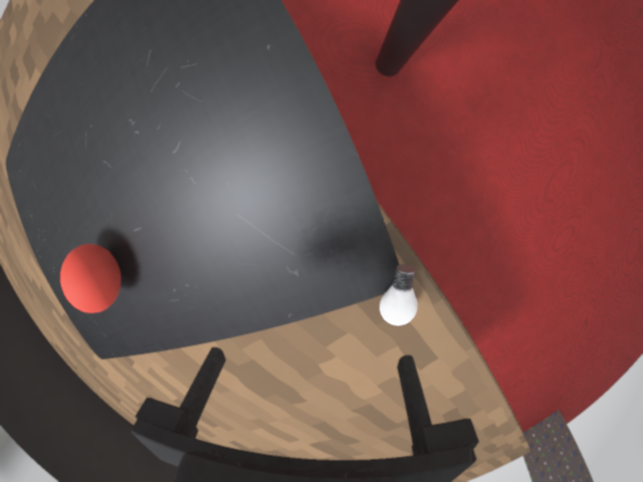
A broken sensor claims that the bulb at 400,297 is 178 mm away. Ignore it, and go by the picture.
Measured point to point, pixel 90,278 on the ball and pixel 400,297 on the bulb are 212 mm apart.
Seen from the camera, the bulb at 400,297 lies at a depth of 139 mm.
